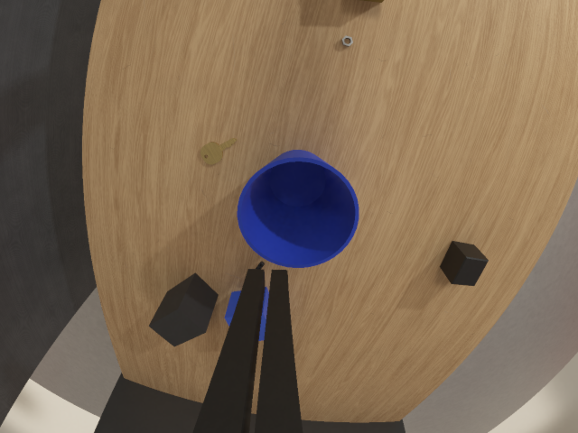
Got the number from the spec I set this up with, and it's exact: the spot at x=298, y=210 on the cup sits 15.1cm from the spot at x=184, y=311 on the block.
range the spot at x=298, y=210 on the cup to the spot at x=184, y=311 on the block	15.1cm
